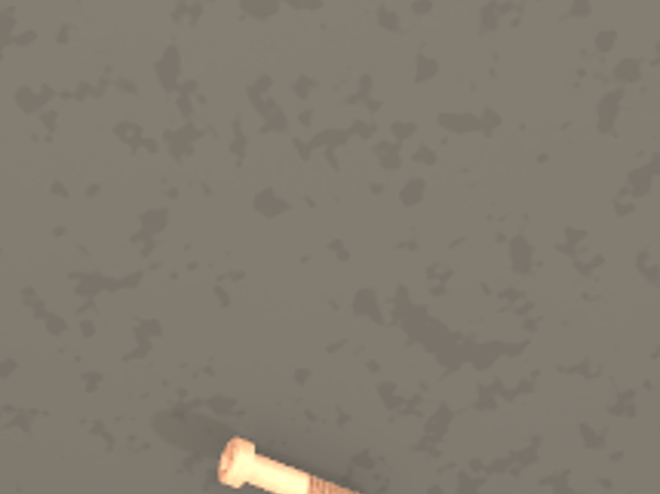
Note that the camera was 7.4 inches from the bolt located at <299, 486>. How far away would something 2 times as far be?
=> 14.8 inches
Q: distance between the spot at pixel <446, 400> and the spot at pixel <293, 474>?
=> 1 inch
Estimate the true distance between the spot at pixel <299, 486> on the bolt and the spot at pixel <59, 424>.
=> 1.5 inches
